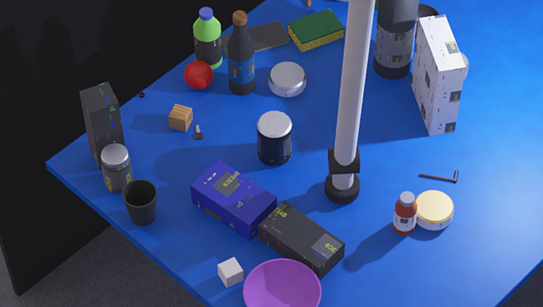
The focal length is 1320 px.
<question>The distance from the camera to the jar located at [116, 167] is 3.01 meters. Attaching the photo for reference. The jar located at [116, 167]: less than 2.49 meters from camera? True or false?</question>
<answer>False.</answer>
